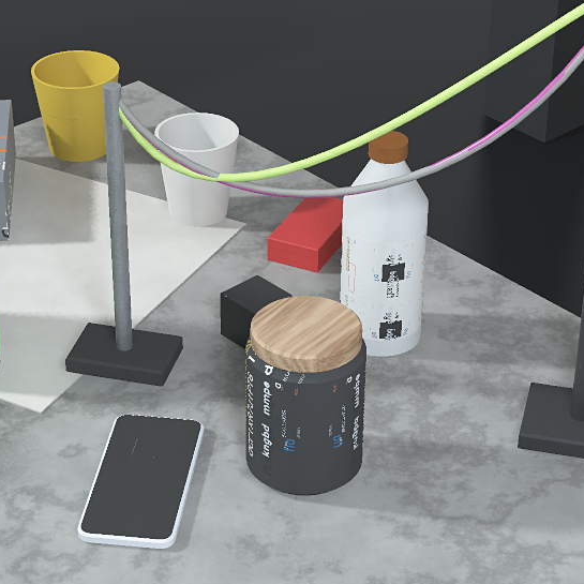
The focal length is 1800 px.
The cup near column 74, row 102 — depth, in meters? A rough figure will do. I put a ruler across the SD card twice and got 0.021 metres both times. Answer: 1.7
